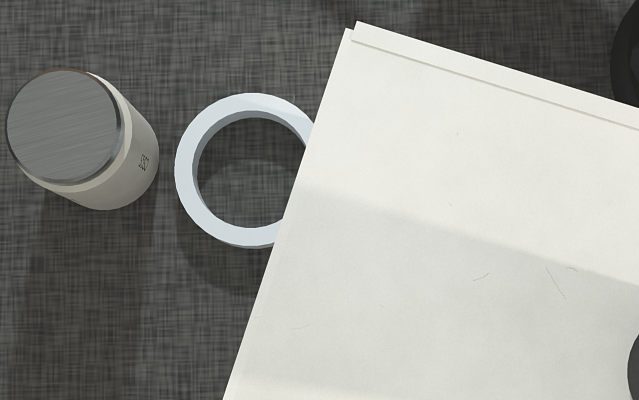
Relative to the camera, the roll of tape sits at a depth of 72 cm.
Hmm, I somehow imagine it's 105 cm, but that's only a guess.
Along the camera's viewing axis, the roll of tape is 72 cm out.
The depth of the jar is 62 cm.
